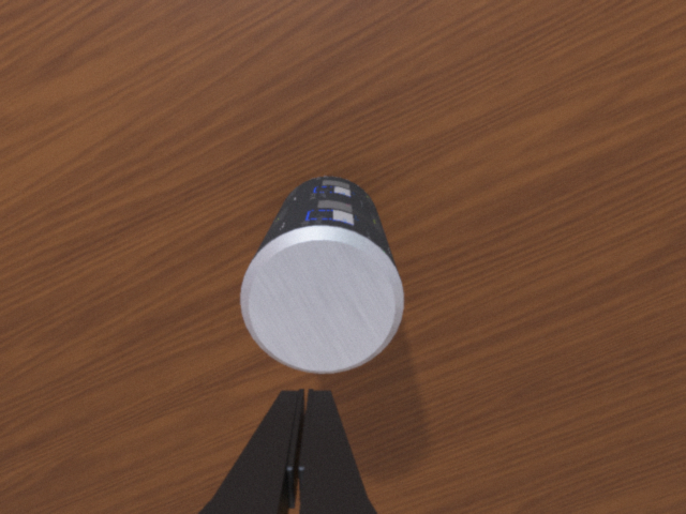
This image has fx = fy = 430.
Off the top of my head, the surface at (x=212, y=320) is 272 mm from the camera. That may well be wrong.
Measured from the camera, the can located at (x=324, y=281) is 165 mm away.
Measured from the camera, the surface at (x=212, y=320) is 308 mm away.
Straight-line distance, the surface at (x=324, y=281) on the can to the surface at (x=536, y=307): 204 mm.
